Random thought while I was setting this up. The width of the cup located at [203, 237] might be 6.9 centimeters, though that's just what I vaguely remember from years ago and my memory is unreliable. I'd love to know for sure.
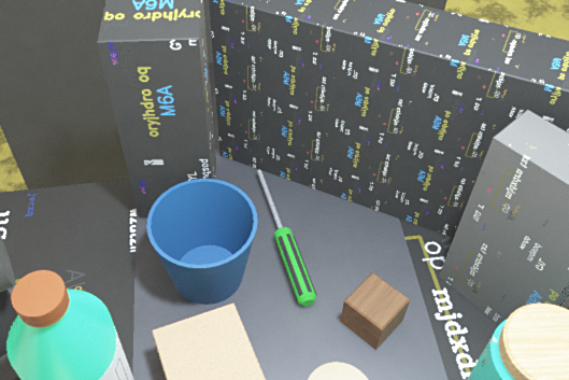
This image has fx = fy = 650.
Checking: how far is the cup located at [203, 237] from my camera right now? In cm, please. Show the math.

True size: about 8.4 cm
Endpoints: (148, 224), (248, 253)
Apparent size = sqrt((248 - 148)^2 + (253 - 224)^2) = 104 px
Distance = focal length * true size / apparent size = 650 * 8.4 / 104 = 52.5 cm
